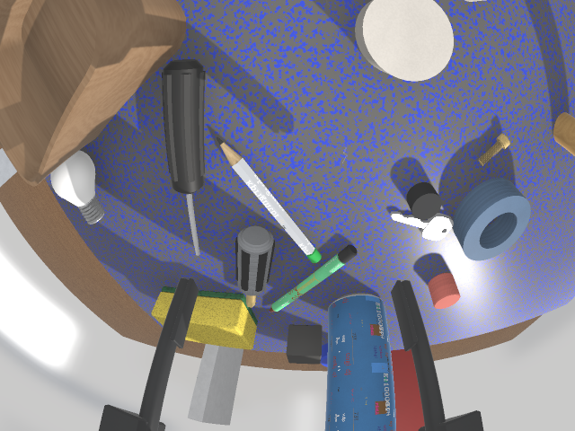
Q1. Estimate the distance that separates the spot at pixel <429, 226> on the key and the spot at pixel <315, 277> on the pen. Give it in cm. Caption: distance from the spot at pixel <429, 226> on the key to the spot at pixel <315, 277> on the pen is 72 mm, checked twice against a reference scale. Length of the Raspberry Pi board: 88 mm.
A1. Using the given value, 7.2cm.

